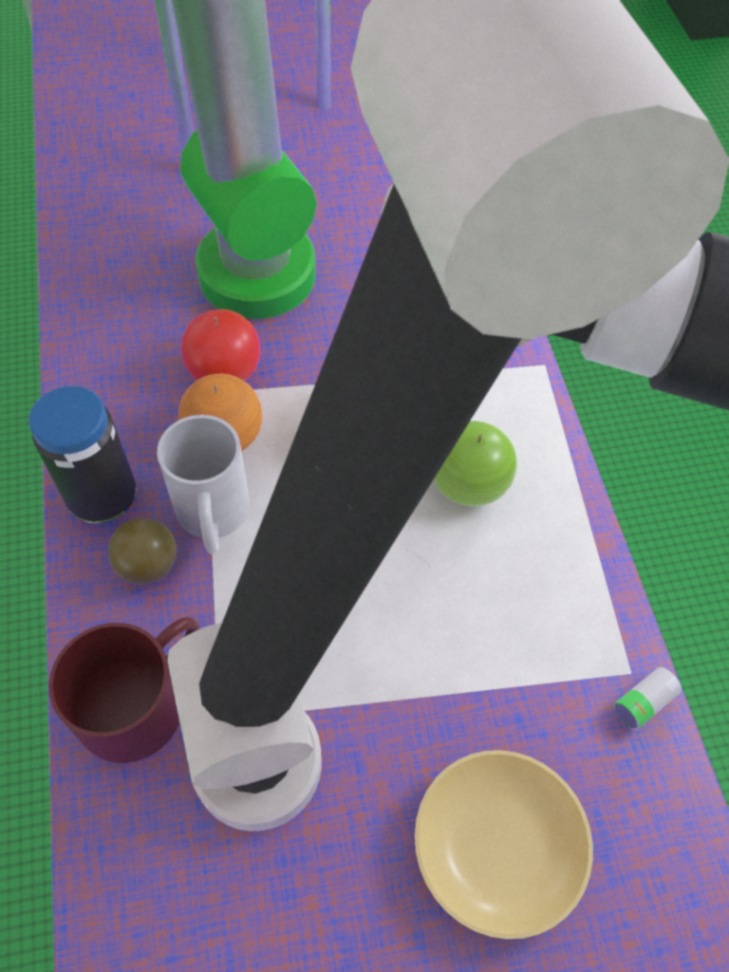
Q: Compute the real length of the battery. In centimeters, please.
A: 5.4
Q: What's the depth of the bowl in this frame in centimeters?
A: 68.7
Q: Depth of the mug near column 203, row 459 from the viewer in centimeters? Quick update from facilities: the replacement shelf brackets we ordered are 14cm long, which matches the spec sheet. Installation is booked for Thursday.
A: 82.3
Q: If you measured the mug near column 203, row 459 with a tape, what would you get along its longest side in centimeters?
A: 11.2
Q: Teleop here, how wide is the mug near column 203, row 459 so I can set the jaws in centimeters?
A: 6.5
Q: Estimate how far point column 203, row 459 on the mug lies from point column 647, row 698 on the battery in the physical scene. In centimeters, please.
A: 42.8
